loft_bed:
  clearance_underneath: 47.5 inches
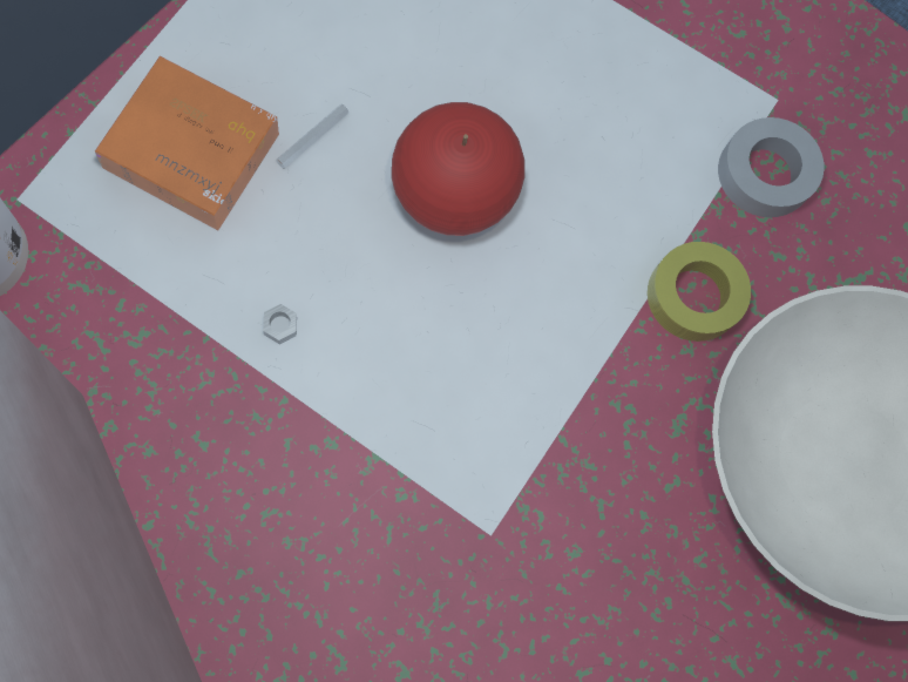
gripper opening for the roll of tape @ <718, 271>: 2.3 inches
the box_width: 3.4 inches
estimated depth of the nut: 27.7 inches
